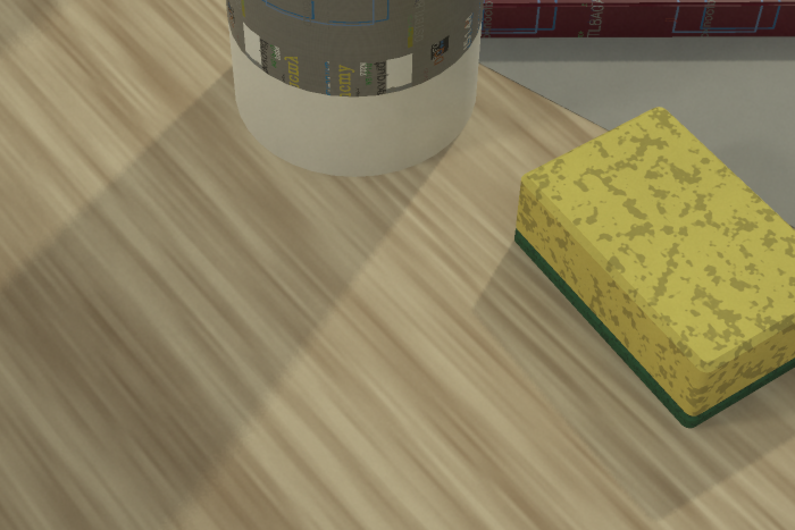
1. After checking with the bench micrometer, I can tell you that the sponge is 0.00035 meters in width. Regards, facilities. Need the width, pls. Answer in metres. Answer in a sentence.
0.00035 meters can't be right. It looks like about 0.065 meters.
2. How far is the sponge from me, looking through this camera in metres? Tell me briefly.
Somewhere near 0.471 meters.
